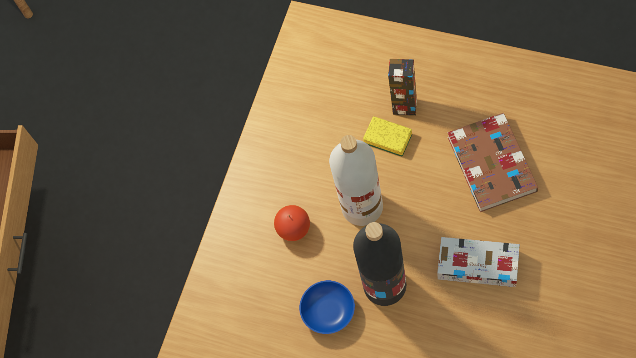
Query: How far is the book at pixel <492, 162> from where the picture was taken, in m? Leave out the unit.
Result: 2.3
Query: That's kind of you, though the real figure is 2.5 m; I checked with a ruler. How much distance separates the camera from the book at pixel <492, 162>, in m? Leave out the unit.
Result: 2.5
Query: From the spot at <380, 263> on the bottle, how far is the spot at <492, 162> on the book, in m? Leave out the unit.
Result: 0.46
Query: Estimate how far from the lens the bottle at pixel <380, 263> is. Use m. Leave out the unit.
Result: 2.18
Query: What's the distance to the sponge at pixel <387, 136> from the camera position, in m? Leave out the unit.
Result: 2.56
